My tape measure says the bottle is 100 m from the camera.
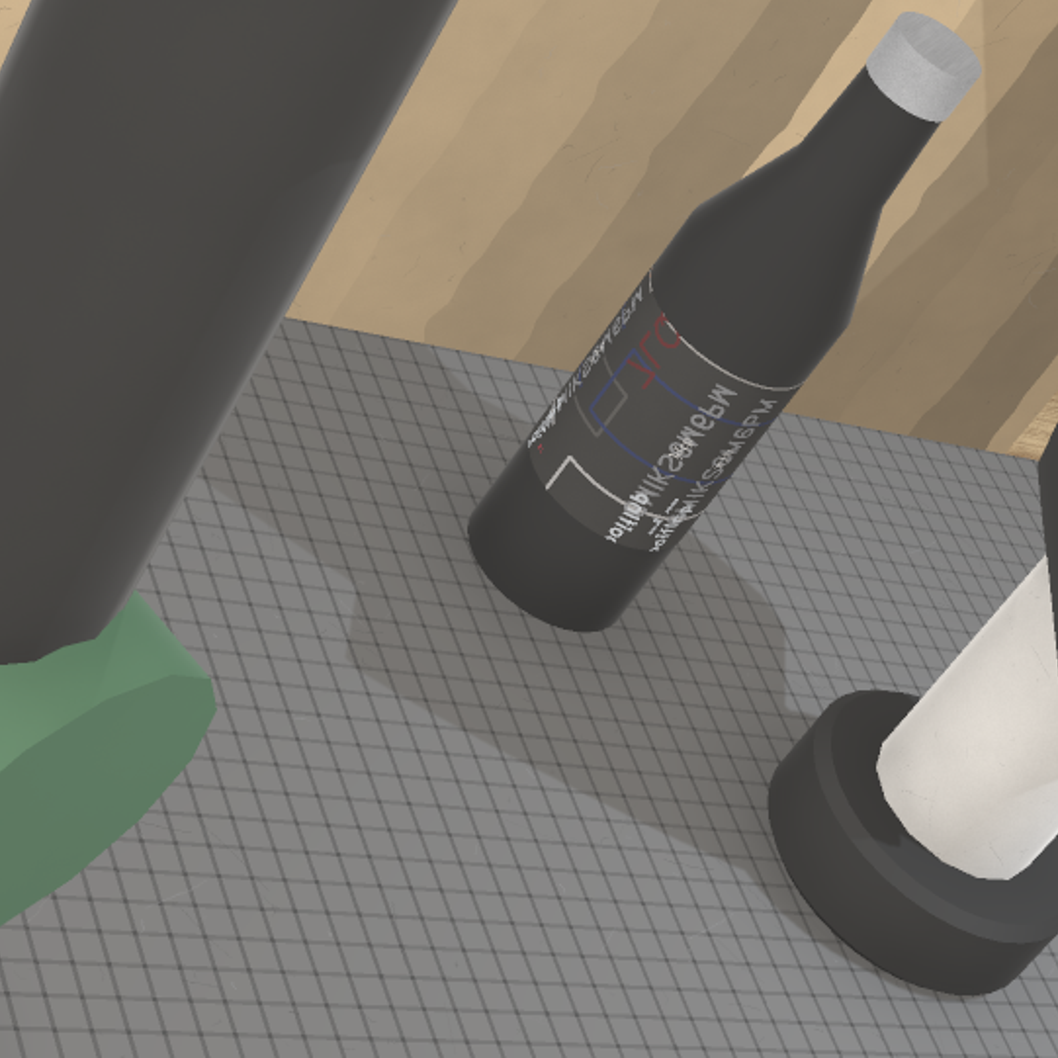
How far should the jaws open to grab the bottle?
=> 5.8 centimeters
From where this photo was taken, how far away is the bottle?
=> I think there's been a mix-up: it looks like 100 centimeters, not 100 m.
